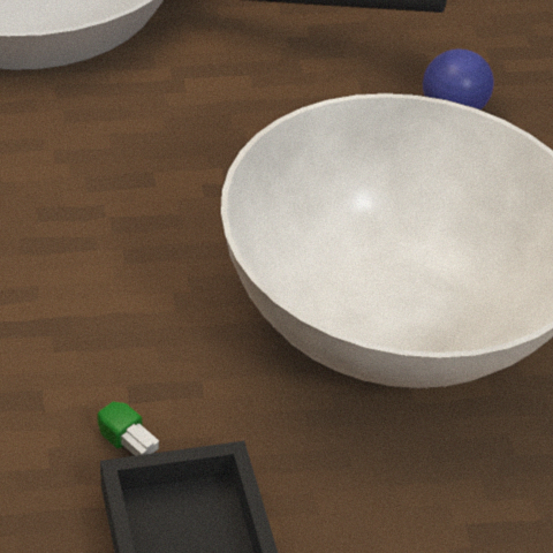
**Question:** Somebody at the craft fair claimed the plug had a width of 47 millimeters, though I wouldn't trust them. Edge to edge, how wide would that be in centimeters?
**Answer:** 2

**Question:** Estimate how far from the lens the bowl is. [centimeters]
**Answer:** 81.2

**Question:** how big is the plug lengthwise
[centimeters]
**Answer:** 3.3

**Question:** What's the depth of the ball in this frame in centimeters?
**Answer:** 86.5

